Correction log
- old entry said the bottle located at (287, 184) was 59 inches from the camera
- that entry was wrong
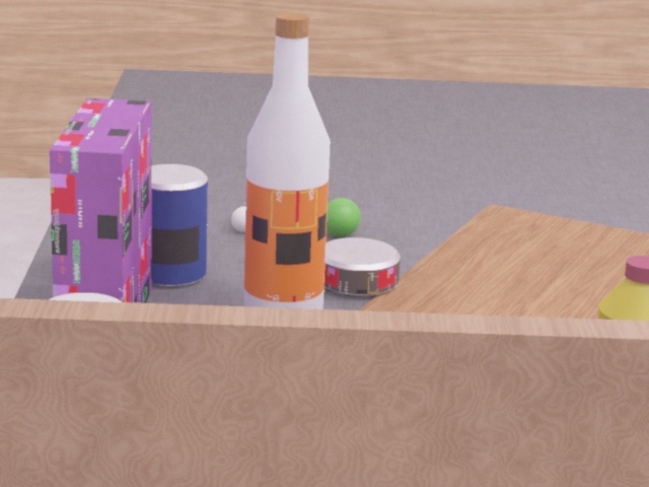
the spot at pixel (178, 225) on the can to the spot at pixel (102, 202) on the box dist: 8 inches
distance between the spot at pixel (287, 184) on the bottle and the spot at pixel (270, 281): 4 inches
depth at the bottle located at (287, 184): 55 inches
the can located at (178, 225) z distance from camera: 61 inches
